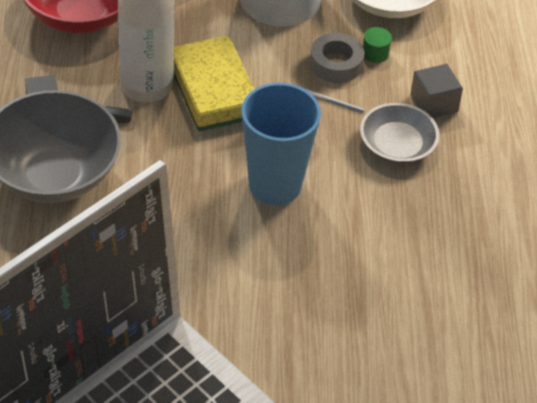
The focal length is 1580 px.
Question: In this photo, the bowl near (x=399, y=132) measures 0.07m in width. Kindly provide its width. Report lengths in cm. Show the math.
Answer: Actual size = 7.0 cm (your figure)
There's nothing to calculate: the width is 7.0 cm.
